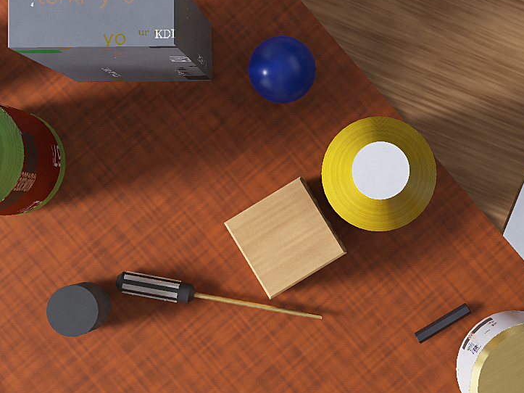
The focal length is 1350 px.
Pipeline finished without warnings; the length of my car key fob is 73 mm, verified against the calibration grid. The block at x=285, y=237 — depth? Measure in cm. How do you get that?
True span ≈ 5.4 cm
Edges: (247, 260), (324, 214)
Span in pixels = √((324 − 247)² + (260 − 214)²) = 90 px
Distance = focal length × true span ÷ span in pixels = 1350 × 5.4 ÷ 90 = 81.0 cm
